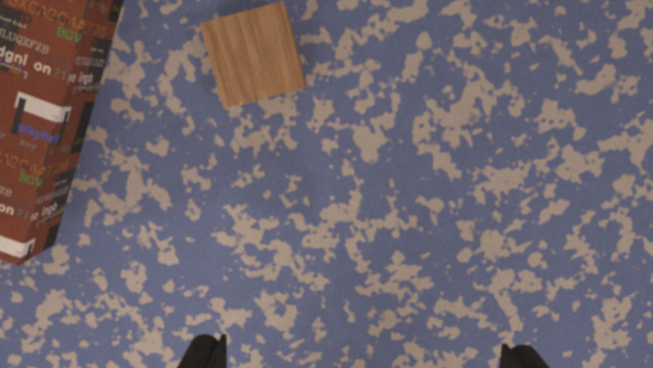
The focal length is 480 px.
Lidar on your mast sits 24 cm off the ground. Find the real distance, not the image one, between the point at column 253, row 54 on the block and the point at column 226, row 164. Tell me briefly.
Approximately 6.7 cm.

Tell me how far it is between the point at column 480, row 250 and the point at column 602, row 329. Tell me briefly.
Close to 8.5 cm.

